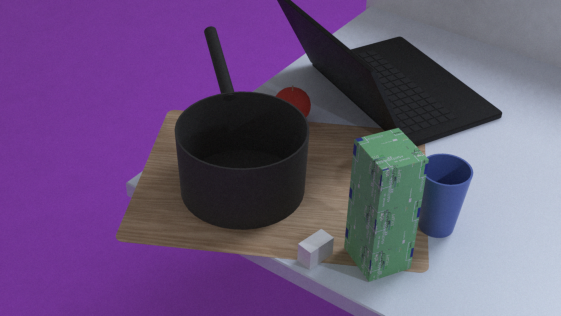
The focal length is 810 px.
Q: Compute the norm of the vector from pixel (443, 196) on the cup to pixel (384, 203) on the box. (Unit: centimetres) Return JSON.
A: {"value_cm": 14}
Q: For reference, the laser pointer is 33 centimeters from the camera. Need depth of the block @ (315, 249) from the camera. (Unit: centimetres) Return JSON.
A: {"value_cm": 111}
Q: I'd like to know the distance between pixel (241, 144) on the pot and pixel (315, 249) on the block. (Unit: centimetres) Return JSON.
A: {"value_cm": 29}
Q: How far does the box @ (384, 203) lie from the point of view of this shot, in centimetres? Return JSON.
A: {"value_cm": 103}
